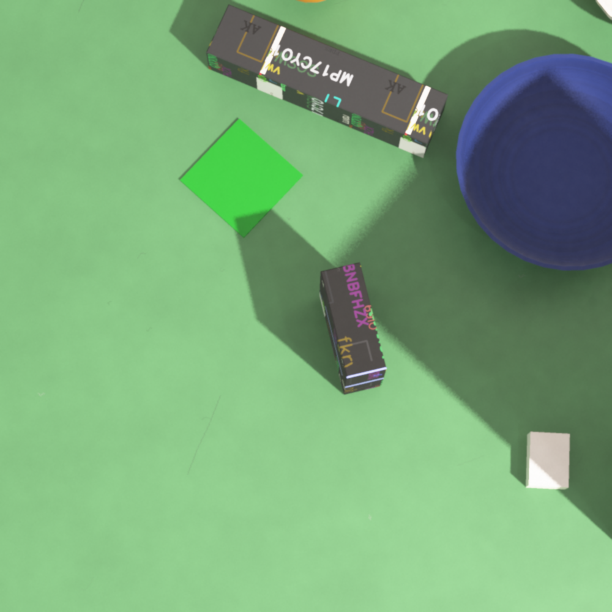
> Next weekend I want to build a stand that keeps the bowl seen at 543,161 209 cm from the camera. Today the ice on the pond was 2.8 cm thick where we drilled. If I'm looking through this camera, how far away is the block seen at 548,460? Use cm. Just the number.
120.1
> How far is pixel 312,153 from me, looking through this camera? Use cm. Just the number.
126.3
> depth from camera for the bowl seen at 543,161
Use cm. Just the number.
125.8
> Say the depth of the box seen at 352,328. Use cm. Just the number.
115.1
